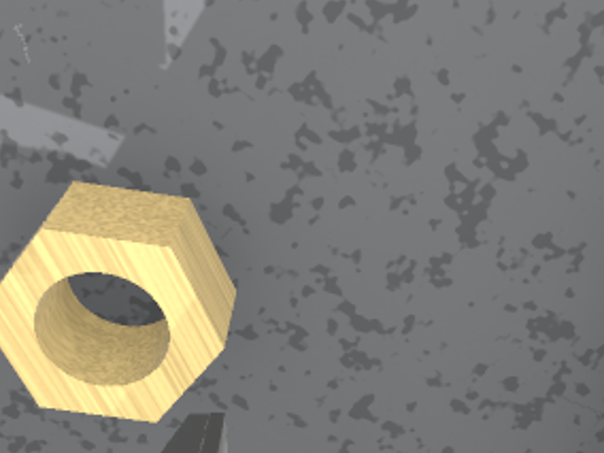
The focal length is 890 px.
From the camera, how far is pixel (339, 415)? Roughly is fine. 16 cm
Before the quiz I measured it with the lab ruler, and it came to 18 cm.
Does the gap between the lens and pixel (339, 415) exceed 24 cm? No
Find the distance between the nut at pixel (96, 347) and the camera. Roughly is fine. 16 cm
